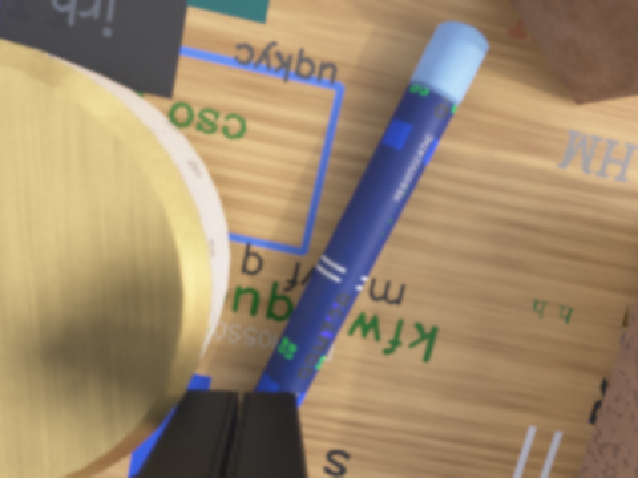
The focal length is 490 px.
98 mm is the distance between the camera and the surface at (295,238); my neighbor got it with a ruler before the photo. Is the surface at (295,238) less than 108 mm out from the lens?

yep

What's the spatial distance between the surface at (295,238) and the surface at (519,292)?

47 mm

